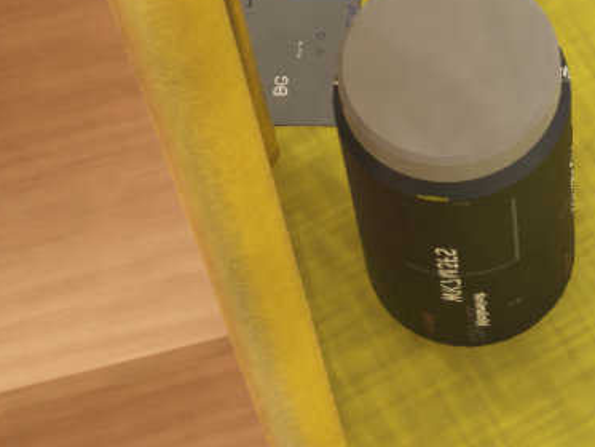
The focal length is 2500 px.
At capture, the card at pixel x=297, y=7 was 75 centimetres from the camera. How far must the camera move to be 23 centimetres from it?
52 centimetres
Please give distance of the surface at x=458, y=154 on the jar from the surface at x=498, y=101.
1.7 centimetres
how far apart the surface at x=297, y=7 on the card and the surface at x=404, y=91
15.2 centimetres
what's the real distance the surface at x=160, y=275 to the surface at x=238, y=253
5 centimetres
